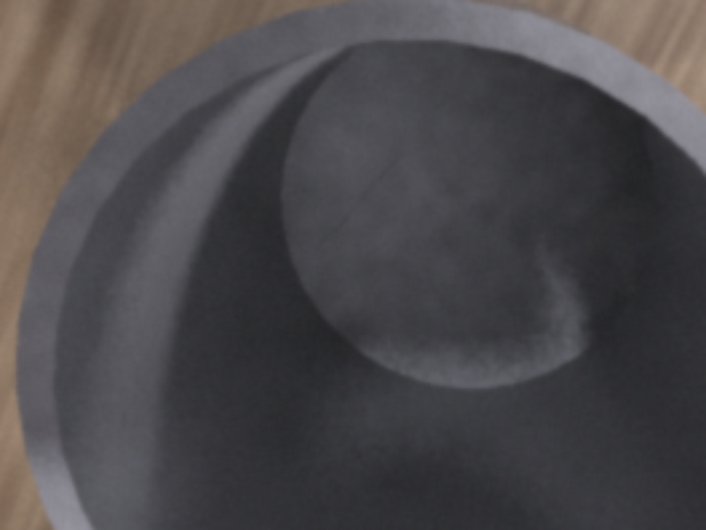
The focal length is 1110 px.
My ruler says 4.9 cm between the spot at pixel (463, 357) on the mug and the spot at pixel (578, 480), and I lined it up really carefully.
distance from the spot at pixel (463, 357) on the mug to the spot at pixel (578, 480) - 4.9 cm
